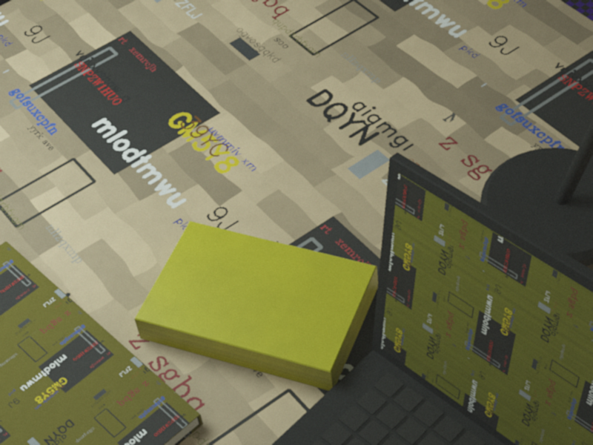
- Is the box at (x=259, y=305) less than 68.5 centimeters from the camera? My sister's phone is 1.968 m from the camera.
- No
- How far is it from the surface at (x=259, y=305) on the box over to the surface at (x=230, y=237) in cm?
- Approximately 7.4 centimeters
